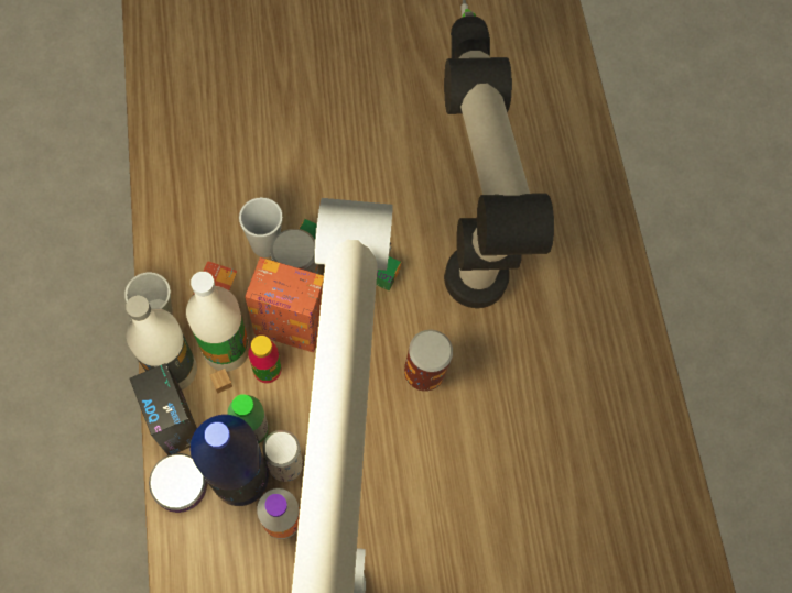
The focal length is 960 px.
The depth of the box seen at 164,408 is 136 cm.
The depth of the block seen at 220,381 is 151 cm.
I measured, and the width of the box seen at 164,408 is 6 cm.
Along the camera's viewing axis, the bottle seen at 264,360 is 141 cm out.
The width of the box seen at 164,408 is 6 cm.
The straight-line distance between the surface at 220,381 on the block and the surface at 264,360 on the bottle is 11 cm.
